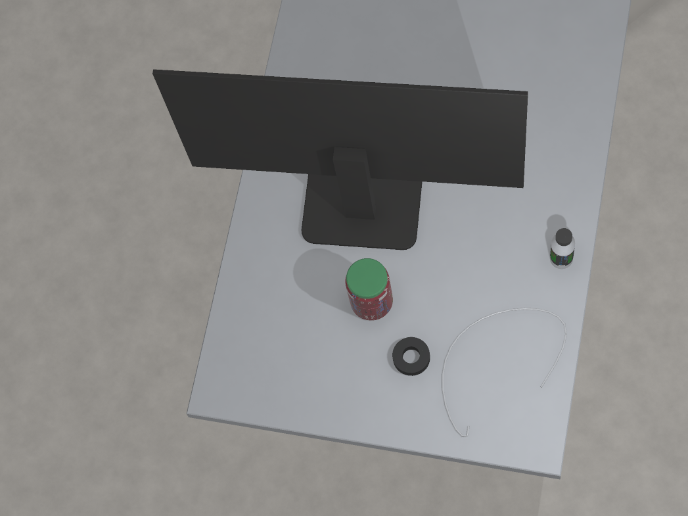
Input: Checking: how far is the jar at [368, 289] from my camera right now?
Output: ~2.88m
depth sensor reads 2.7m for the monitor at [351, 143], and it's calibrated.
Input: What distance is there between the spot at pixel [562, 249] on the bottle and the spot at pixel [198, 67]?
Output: ~1.47m
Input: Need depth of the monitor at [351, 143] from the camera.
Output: 2.7m
